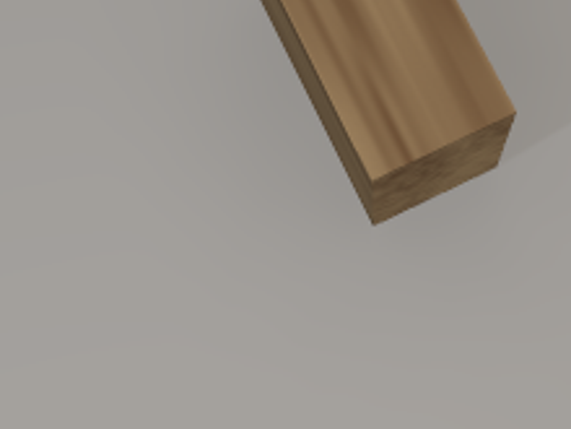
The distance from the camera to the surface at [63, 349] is 222 millimetres.
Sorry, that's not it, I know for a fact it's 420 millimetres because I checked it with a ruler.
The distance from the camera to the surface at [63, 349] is 420 millimetres.
